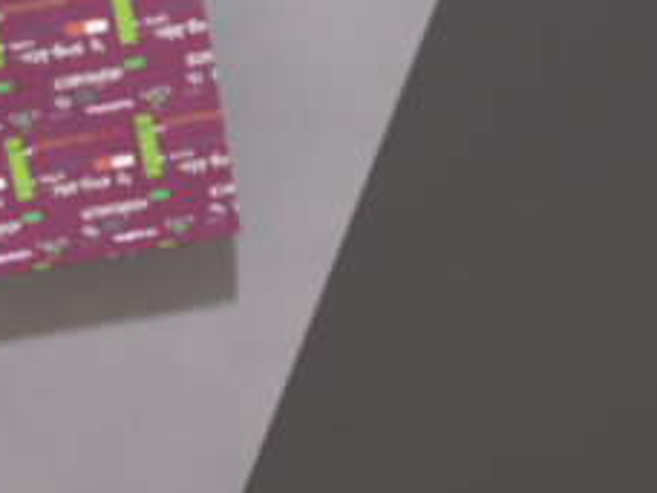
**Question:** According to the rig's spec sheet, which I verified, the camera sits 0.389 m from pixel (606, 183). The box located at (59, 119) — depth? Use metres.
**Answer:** 0.318

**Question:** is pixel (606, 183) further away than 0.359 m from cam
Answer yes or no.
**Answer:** yes

